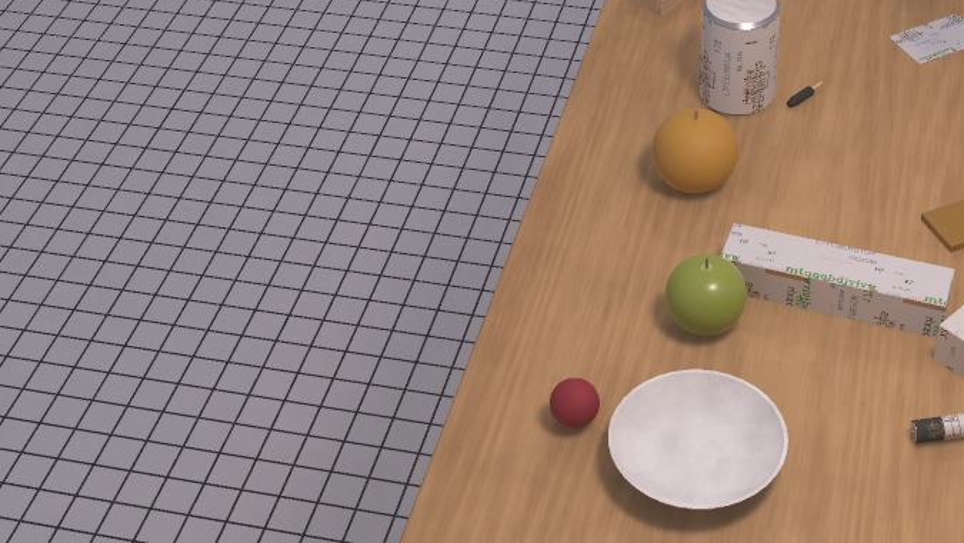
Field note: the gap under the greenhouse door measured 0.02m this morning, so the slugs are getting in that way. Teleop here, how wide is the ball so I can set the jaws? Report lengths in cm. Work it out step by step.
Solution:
Depth ≈ 126.6 cm
Opposite edges: (550, 402), (599, 402)
Size in pixels = 599 − 550 = 49 px
Focal length ≈ 1620 px
Physical size = depth × size in pixels / focal length = 126.6 × 49 / 1620 = 3.8 cm
